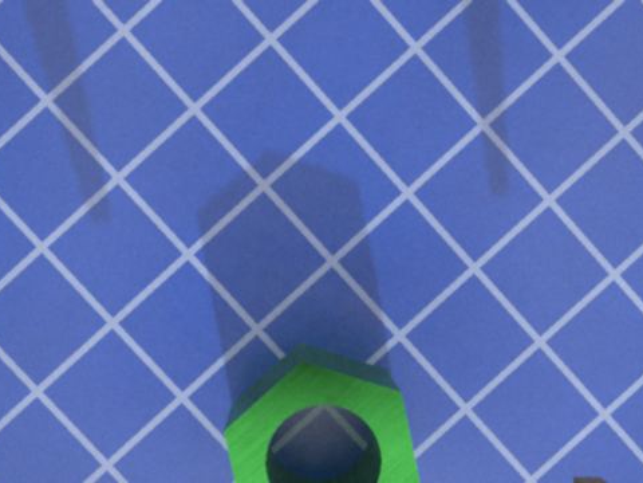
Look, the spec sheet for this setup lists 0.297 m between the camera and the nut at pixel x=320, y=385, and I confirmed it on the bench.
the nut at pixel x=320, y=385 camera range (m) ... 0.297
